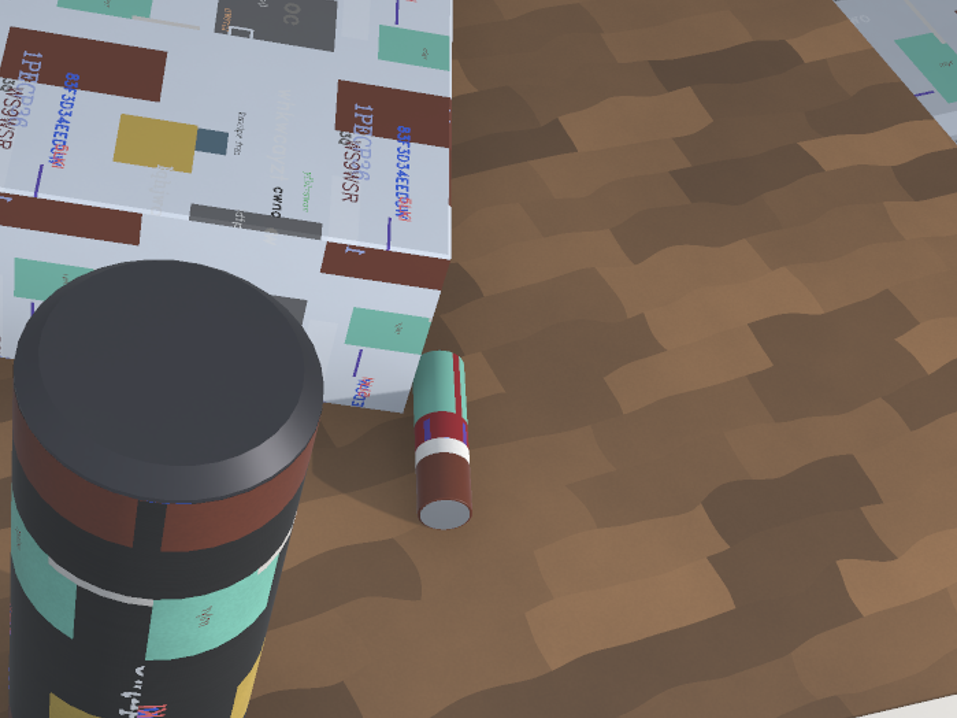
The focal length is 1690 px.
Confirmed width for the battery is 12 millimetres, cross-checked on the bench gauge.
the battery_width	12 millimetres
